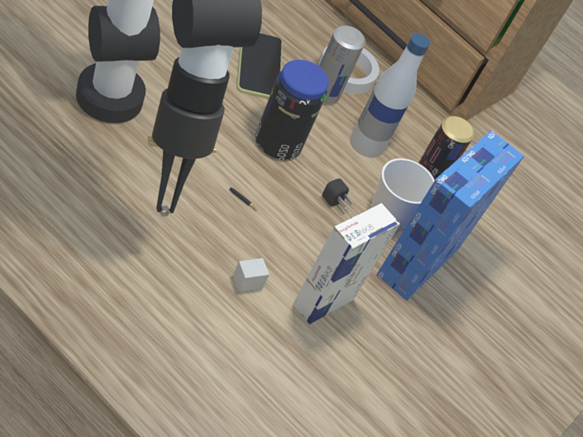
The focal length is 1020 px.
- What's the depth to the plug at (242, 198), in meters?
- 1.5 meters, roughly.
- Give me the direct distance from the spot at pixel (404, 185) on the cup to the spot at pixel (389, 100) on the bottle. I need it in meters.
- Close to 0.13 meters.
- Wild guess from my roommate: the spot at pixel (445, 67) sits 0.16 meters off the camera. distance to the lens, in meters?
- I'd say 1.71 meters.
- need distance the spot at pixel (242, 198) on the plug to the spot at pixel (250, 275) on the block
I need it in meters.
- Around 0.16 meters.
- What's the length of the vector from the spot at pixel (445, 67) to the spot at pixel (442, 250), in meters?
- Just about 0.44 meters.
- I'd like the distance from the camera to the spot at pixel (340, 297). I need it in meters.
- Roughly 1.4 meters.
